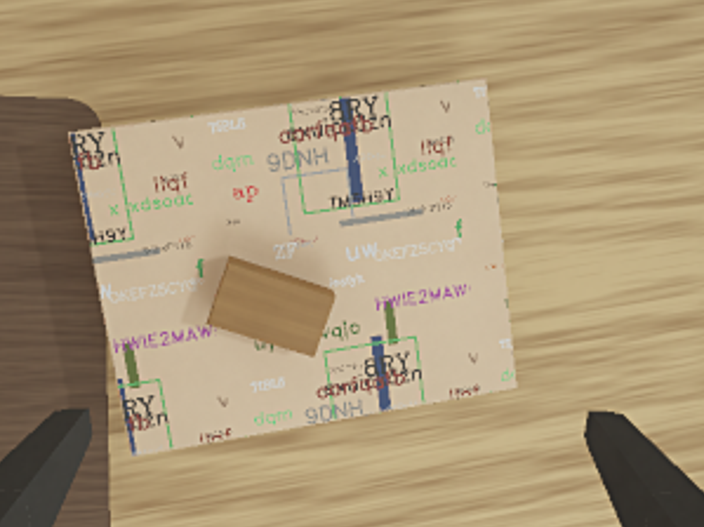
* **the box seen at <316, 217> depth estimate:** 11.3 inches
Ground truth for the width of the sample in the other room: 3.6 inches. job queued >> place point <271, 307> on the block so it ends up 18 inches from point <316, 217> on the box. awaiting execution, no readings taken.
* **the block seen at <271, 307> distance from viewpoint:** 10.8 inches
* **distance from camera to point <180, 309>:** 11.3 inches
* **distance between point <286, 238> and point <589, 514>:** 9.2 inches
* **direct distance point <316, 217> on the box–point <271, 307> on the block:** 1.7 inches
